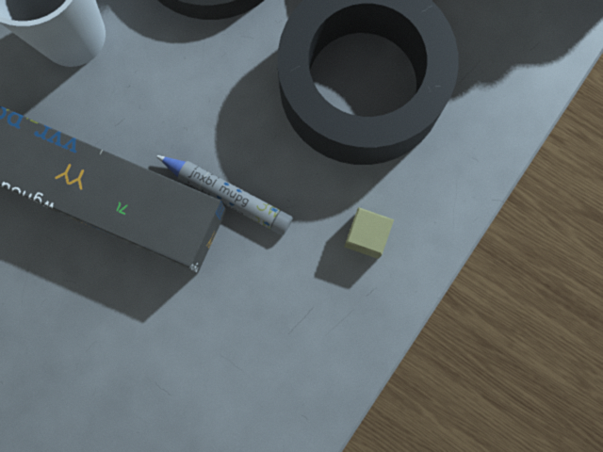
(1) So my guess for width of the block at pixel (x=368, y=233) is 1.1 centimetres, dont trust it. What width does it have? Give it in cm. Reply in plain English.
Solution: In reality, the block at pixel (x=368, y=233) is 2.4 centimetres wide.
